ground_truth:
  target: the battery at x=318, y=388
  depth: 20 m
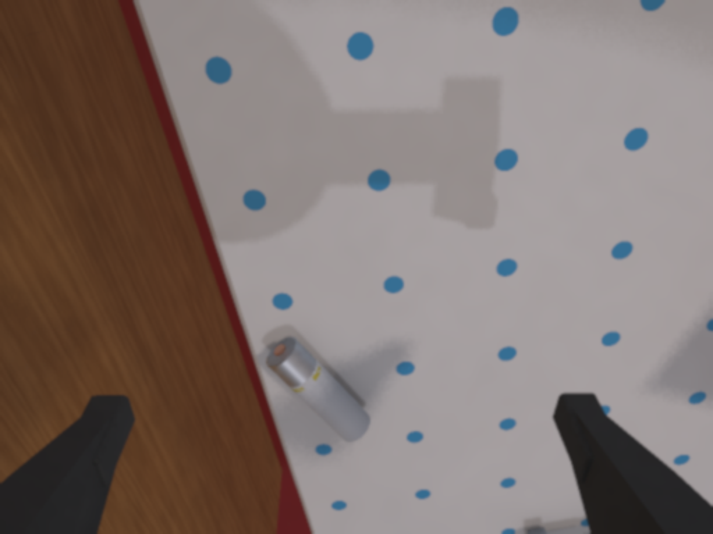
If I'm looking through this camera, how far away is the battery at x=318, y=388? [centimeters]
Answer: 20 m can't be right. It looks like about 20 cm.
